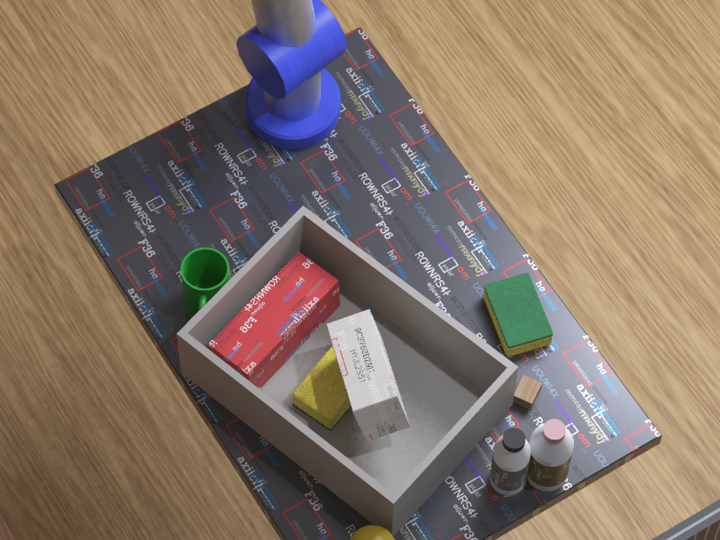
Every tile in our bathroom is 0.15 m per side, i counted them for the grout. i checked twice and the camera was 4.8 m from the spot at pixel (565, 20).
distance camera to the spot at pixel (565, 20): 4.8 m
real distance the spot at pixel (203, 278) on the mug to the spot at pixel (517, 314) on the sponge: 0.4 m
